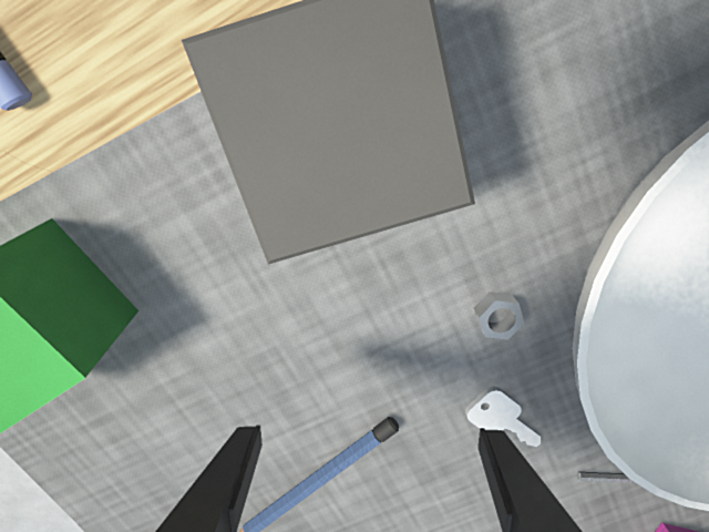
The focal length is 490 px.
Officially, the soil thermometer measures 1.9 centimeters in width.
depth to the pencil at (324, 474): 21.8 centimeters
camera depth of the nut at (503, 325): 19.7 centimeters
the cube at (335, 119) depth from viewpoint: 11.5 centimeters
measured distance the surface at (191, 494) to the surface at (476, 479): 15.7 centimeters
